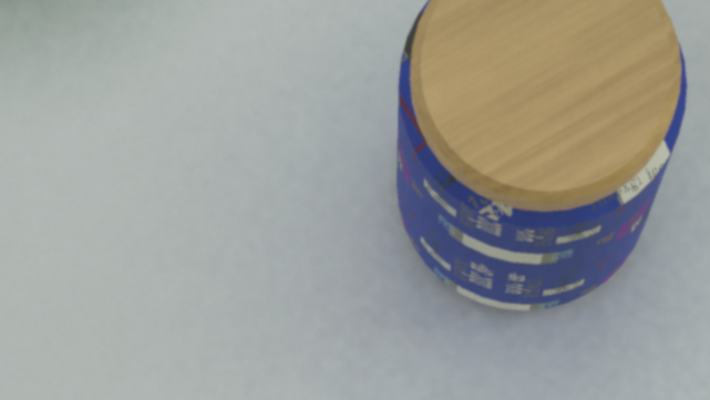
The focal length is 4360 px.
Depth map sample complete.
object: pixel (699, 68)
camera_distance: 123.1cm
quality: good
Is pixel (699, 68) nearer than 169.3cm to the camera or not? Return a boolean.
True
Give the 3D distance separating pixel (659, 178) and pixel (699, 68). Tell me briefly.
Straight line: 13.7cm.
